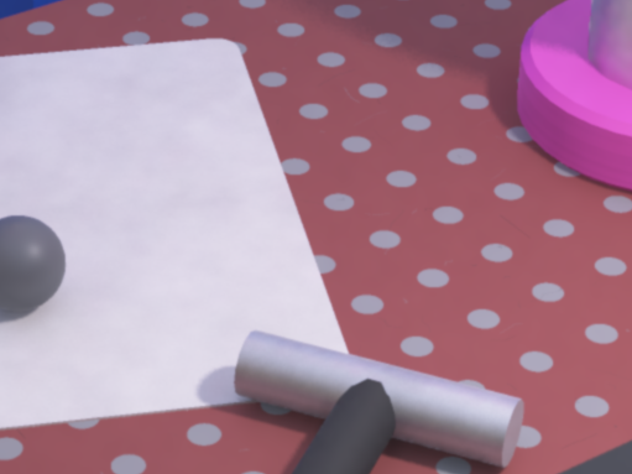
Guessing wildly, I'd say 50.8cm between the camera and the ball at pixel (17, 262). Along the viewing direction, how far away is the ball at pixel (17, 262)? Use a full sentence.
In camera coordinates, the ball at pixel (17, 262) has a depth of 98.2cm.
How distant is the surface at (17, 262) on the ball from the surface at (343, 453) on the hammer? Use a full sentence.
The direct distance between the surface at (343, 453) on the hammer and the surface at (17, 262) on the ball works out to 17cm.
